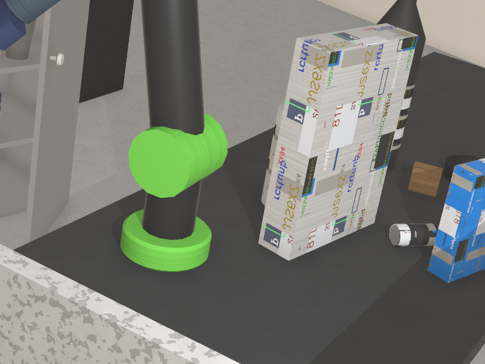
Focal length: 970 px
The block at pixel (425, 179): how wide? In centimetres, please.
5 cm, roughly.

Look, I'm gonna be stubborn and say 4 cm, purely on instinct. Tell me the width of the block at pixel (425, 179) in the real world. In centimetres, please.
My estimate is 5 cm.

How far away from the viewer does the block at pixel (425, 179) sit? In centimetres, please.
158 cm or so.

